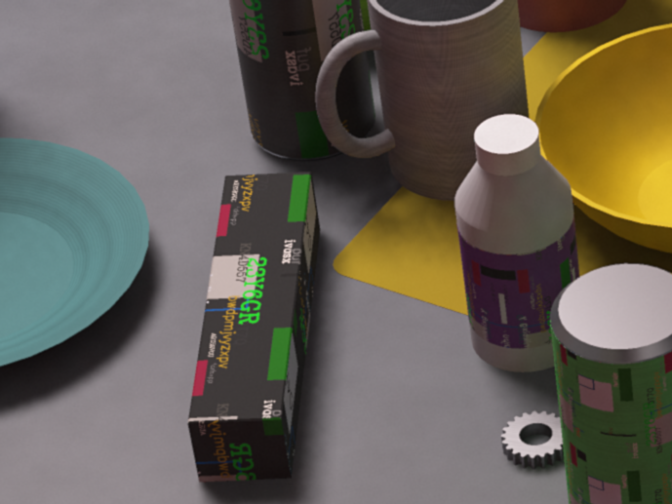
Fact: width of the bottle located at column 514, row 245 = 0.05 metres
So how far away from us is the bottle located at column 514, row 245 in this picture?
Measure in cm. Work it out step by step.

Real span: about 5.0 cm (given)
Edges: (461, 249), (576, 236)
Apparent span = sqrt((576 - 461)^2 + (249 - 236)^2) = 116 px
Focal length: about 3530 px
Depth = focal length * real span / apparent span = 3530 * 5.0 / 116 = 152.2 cm
